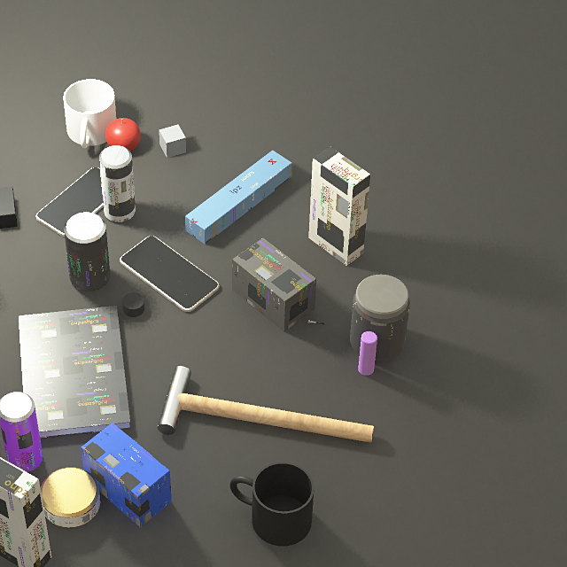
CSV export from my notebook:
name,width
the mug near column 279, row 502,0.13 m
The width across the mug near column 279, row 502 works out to 0.13 m.
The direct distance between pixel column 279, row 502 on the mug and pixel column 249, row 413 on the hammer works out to 0.2 m.
